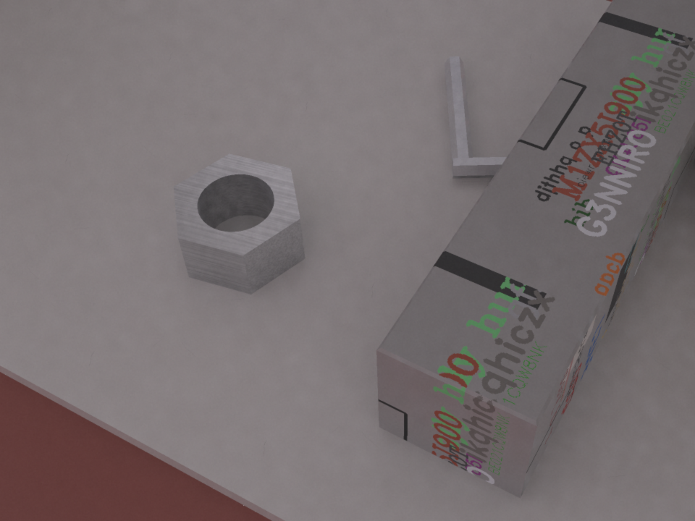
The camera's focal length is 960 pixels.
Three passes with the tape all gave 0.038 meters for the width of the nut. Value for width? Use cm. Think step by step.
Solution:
Physical span = 3.8 cm (given)
Answer: 3.8 cm
